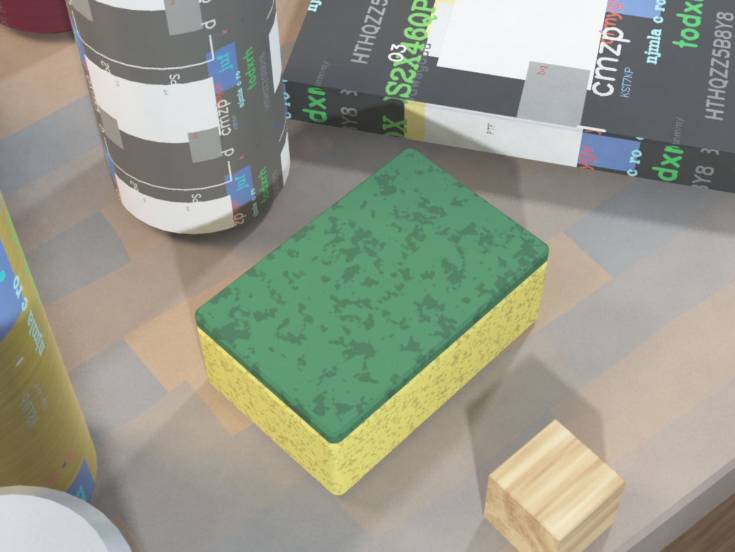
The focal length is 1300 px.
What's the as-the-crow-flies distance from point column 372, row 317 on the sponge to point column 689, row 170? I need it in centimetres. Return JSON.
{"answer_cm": 14.4}

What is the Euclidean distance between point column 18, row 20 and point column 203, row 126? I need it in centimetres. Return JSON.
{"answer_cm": 14.1}

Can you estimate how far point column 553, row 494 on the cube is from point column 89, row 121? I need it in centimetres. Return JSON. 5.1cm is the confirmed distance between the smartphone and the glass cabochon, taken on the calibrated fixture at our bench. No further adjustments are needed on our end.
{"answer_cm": 23.6}

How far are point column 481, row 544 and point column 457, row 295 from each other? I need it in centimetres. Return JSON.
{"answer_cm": 7.5}

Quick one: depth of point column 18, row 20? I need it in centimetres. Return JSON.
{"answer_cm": 51.2}

